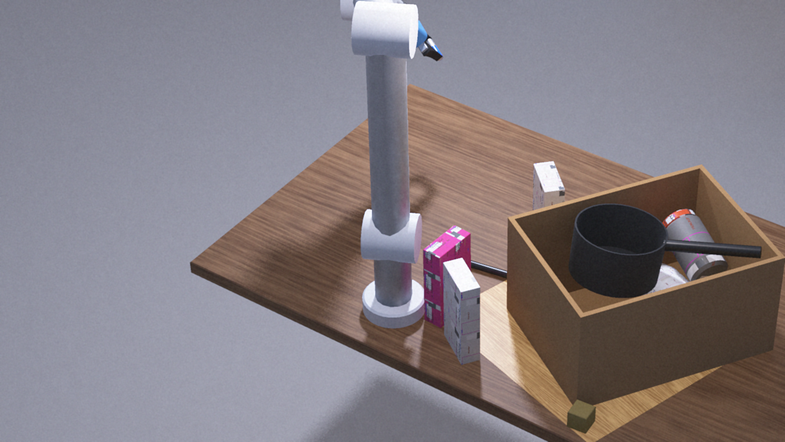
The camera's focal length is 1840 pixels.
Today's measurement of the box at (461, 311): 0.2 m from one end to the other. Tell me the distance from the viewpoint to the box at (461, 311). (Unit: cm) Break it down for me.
Real span = 20.0 cm (given)
Edge pixels: (461, 258), (463, 364)
Span in pixels = sqrt((463 - 461)^2 + (364 - 258)^2) = 106 px
Distance from the camera = focal length * real span / span in pixels = 1840 * 20.0 / 106 = 347.2 cm
